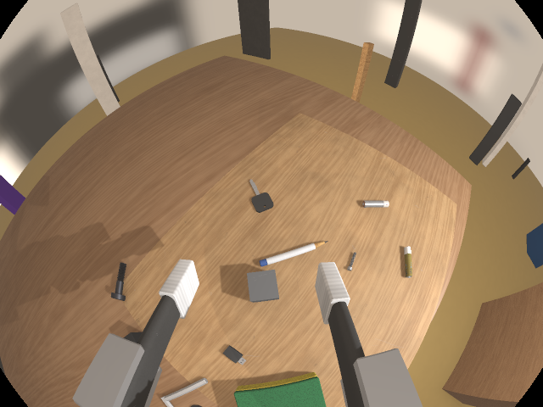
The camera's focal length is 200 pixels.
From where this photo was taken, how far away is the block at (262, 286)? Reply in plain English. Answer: It's about 0.198 m away.
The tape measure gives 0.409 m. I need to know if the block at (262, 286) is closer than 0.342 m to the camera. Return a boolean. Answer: false
